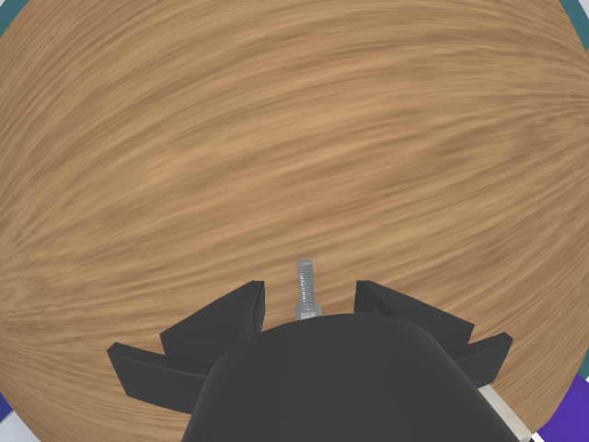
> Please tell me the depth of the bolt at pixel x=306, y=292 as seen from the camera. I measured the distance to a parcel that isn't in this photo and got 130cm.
11.5cm.
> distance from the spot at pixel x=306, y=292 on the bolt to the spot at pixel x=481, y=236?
11.7cm.
